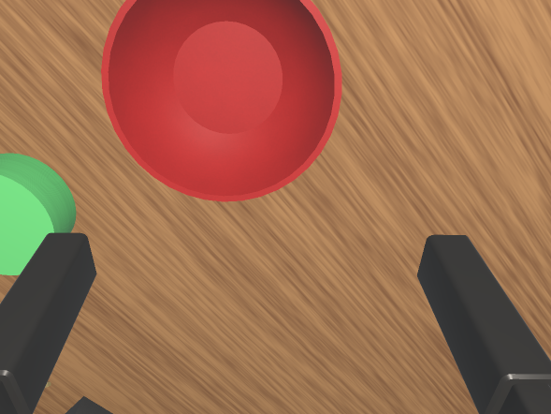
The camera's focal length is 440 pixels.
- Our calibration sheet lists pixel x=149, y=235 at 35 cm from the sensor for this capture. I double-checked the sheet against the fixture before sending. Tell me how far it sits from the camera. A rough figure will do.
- 35 cm
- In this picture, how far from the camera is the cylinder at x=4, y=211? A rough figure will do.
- 30 cm
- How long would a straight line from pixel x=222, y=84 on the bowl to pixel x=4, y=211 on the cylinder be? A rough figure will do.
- 18 cm
